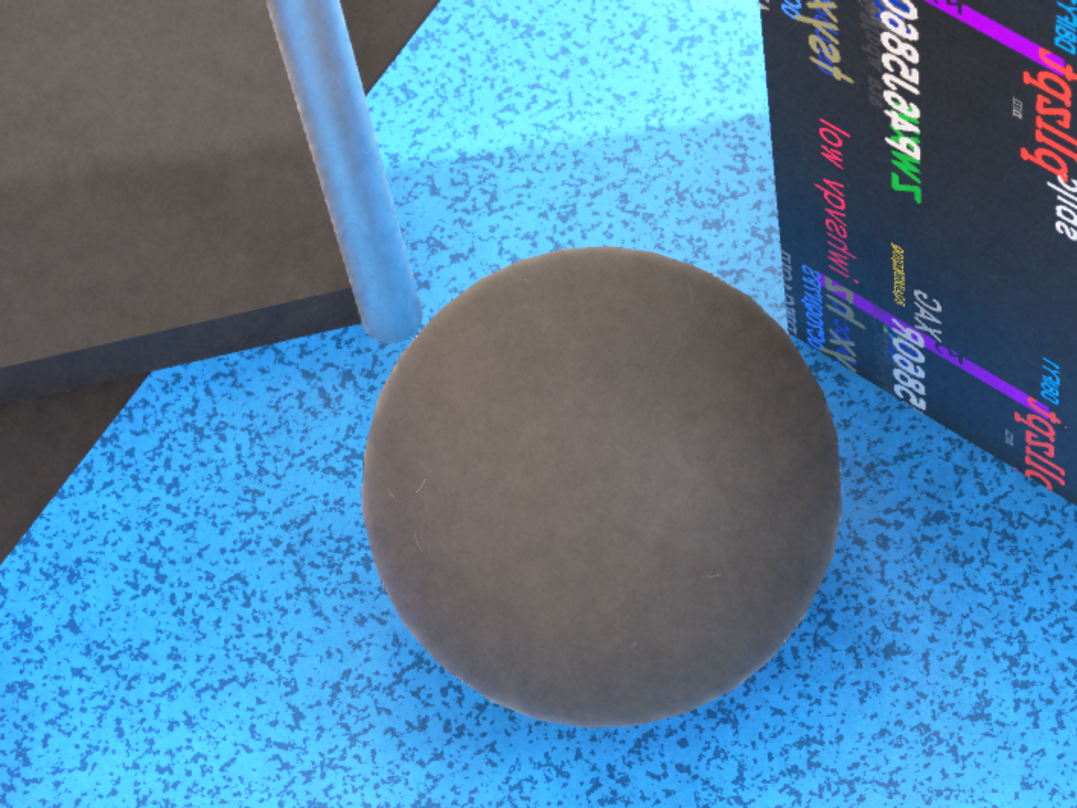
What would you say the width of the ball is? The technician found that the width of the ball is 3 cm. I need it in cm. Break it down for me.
Physical size ~ 3.0 cm (given)
No estimate is needed, so the answer is 3.0 cm.
